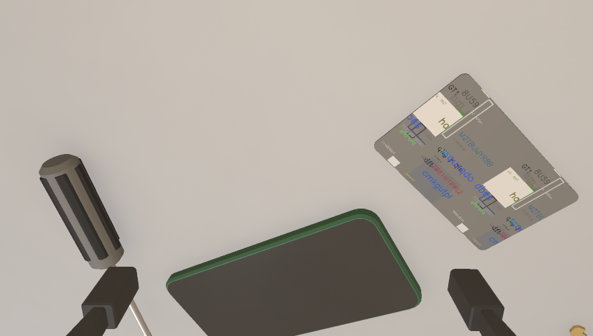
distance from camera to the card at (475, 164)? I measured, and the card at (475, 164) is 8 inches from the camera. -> 8 inches
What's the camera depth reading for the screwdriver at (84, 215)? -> 9.7 inches
